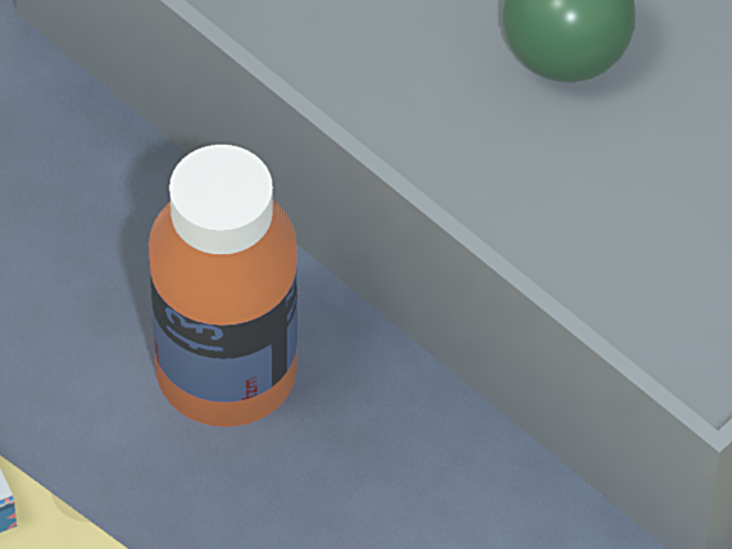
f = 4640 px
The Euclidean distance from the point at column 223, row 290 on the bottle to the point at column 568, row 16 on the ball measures 0.17 metres.
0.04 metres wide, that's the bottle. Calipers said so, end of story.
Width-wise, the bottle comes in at 0.04 metres.
